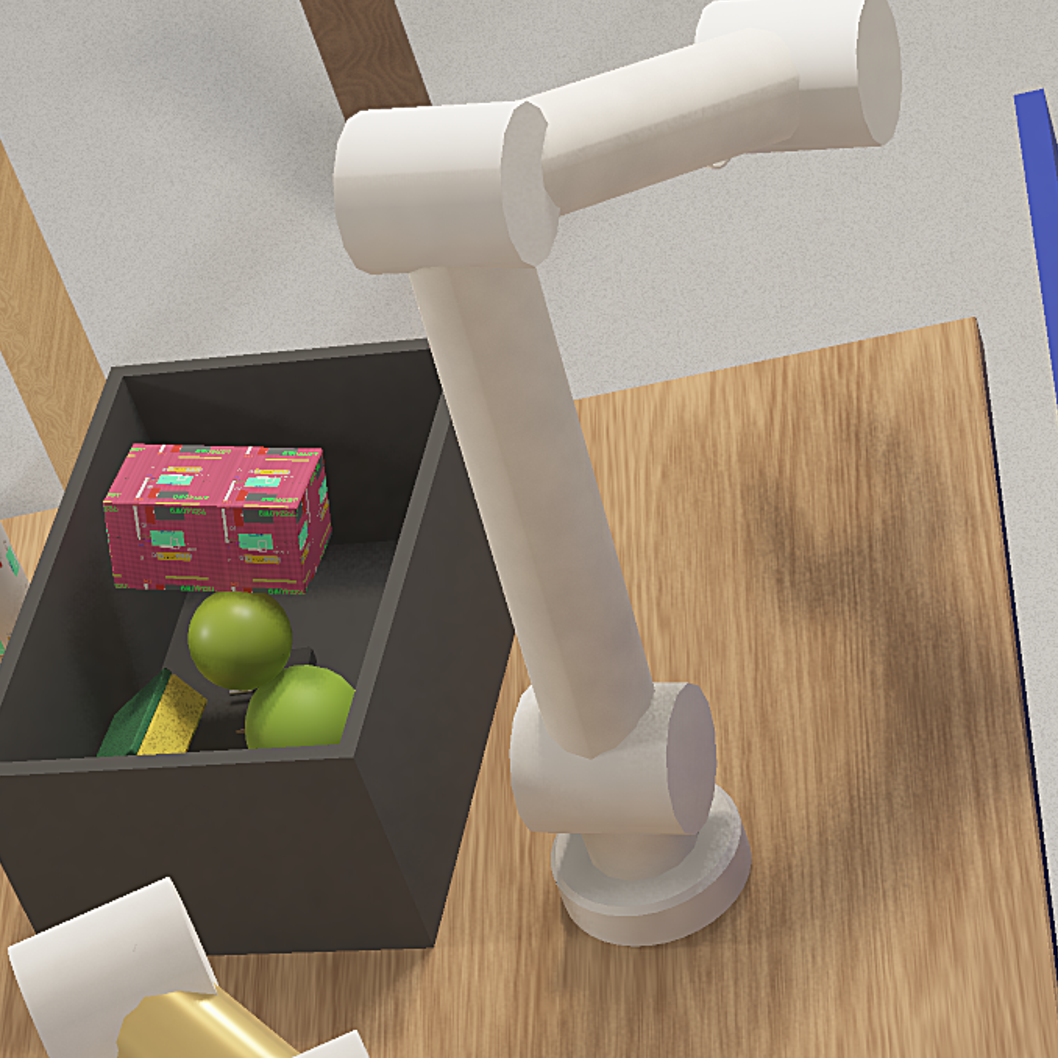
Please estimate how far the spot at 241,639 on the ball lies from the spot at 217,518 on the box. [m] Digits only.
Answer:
0.08
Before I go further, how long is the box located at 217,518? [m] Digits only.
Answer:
0.14
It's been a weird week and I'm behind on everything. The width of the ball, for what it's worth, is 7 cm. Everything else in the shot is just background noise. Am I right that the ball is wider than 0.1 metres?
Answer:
no
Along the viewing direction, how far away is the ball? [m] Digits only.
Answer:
2.98
